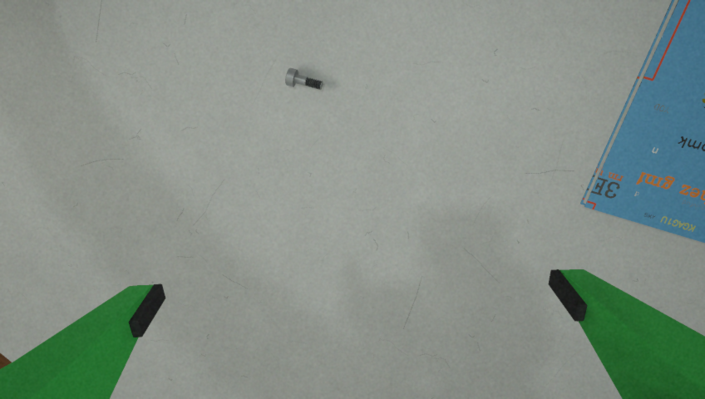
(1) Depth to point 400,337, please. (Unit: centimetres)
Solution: About 44.2 cm.
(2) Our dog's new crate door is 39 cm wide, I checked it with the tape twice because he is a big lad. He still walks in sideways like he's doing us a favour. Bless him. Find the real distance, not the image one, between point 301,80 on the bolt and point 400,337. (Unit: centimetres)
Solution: About 26.7 cm.
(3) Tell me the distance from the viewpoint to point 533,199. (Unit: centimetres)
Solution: About 39.2 cm.
